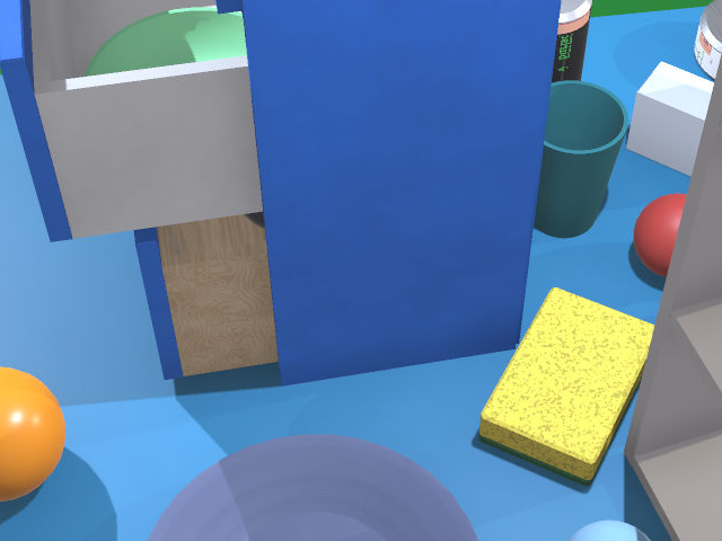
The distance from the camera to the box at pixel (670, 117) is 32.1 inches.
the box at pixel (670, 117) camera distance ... 32.1 inches.
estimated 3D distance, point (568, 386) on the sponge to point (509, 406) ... 1.3 inches.
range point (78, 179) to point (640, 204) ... 14.2 inches.
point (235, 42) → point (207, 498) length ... 9.2 inches.
